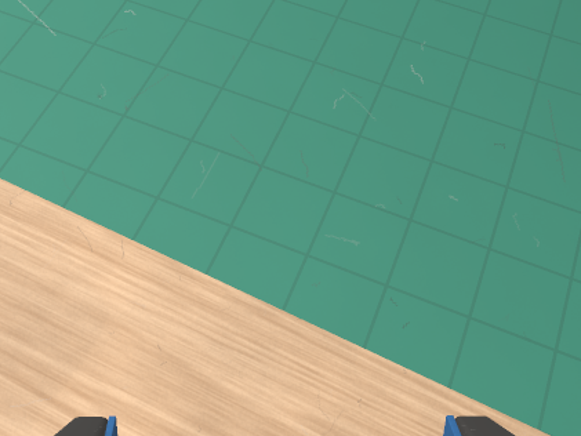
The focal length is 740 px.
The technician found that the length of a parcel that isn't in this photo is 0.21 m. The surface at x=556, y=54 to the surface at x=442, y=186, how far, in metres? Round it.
0.09 m

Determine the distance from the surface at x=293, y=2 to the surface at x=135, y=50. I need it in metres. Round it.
0.07 m

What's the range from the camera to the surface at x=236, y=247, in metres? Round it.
0.26 m

